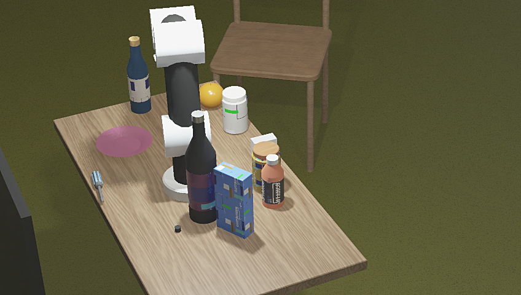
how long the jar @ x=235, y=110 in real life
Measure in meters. 0.13
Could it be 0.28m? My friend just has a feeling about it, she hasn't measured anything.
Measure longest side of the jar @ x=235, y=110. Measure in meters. 0.13
